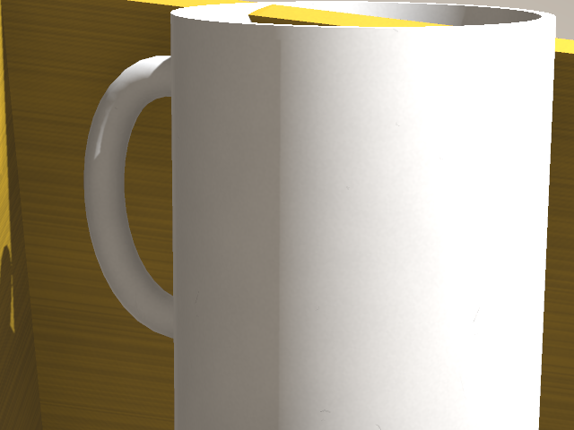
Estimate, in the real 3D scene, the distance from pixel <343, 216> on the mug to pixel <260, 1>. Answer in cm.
Around 202.6 centimeters.
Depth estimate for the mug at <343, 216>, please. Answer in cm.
Around 29 centimeters.
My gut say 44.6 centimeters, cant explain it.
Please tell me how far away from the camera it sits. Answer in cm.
Around 29 centimeters.
